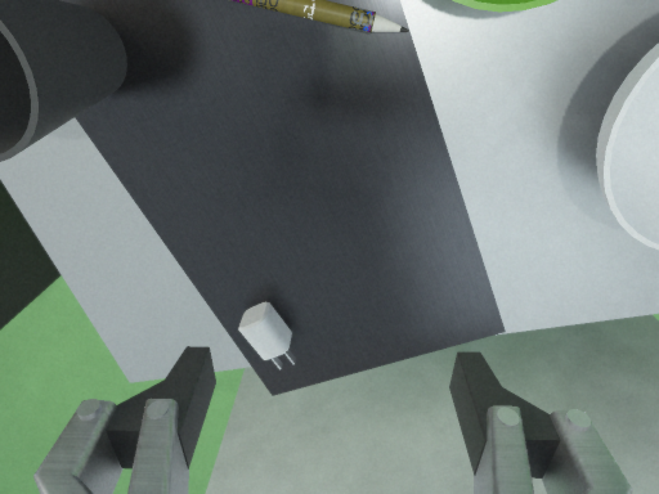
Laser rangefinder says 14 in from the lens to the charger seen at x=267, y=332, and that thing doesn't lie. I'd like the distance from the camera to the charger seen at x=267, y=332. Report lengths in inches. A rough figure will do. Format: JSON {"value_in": 14}
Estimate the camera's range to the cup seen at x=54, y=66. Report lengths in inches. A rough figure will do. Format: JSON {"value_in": 8}
